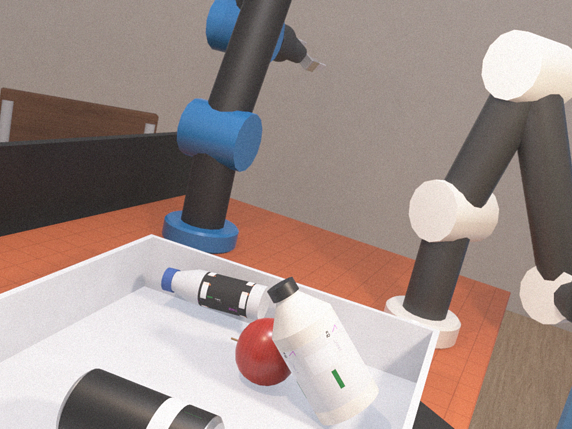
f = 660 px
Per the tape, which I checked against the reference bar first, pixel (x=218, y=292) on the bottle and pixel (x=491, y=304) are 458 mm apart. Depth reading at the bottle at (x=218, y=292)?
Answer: 623 mm.
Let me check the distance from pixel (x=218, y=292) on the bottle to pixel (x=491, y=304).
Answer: 458 mm.
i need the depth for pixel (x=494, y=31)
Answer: 2675 mm.
